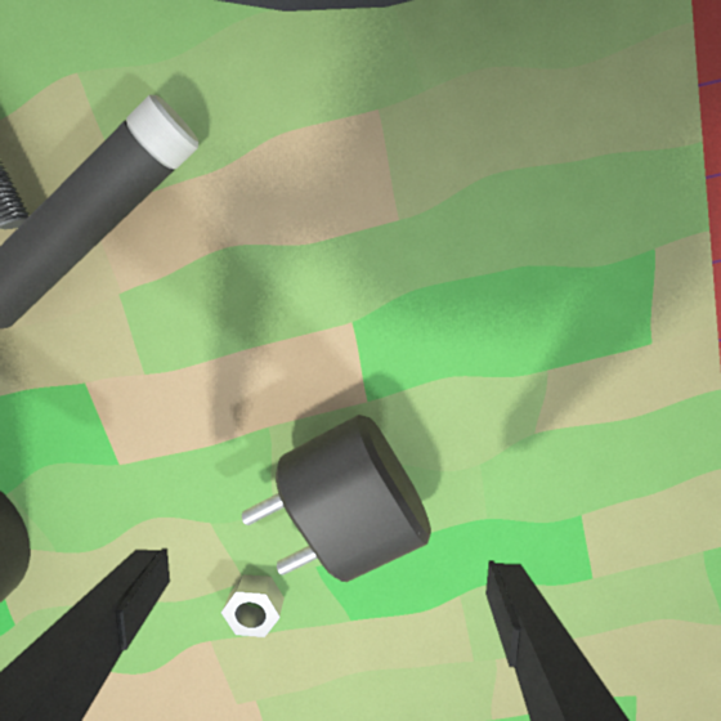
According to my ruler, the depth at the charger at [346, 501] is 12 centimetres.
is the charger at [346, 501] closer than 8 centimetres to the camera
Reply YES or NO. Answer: NO
